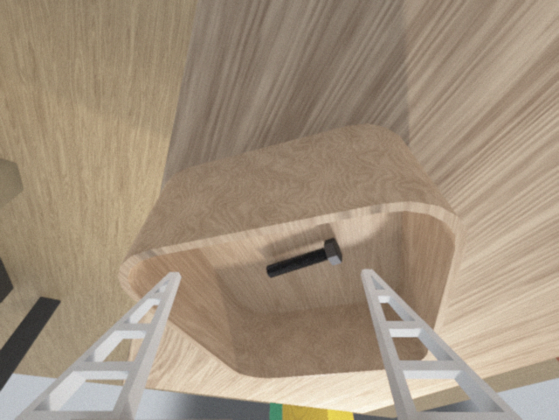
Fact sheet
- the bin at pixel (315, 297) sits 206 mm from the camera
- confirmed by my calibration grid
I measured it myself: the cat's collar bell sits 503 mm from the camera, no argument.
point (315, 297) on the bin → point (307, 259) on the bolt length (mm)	65
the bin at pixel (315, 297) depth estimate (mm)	206
